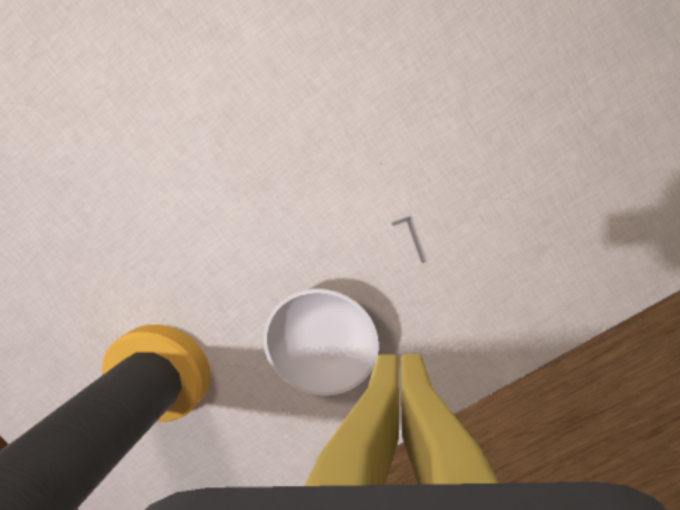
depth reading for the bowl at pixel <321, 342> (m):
0.386
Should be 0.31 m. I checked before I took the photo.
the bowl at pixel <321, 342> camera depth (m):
0.31
